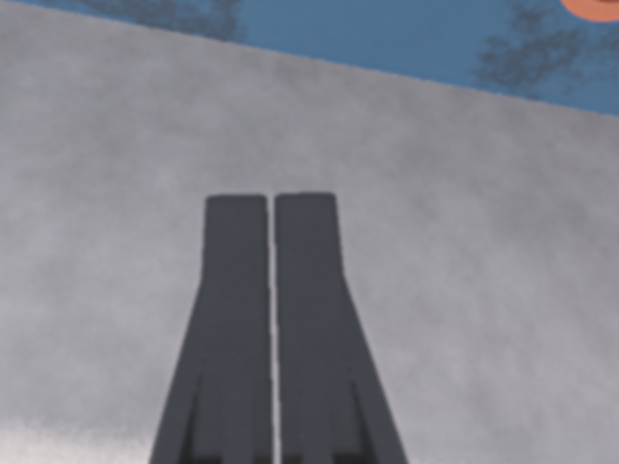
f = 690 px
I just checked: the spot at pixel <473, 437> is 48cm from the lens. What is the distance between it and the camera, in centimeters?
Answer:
48cm.
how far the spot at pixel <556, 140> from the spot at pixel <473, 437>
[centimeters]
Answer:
About 32cm.
